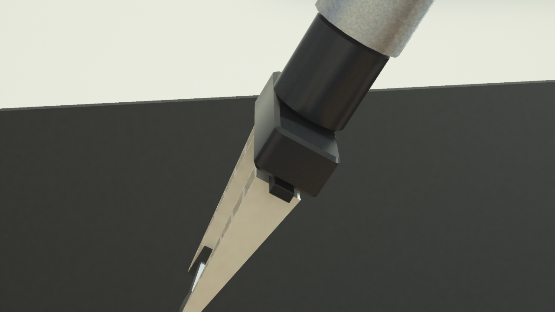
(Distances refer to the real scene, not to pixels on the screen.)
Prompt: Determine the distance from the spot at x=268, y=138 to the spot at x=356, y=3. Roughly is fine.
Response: around 8 cm

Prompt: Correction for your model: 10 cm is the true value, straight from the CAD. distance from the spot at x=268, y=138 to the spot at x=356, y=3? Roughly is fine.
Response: 10 cm

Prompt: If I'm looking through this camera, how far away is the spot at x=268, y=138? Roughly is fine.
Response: around 56 cm

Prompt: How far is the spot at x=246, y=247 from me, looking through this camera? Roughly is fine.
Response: around 61 cm

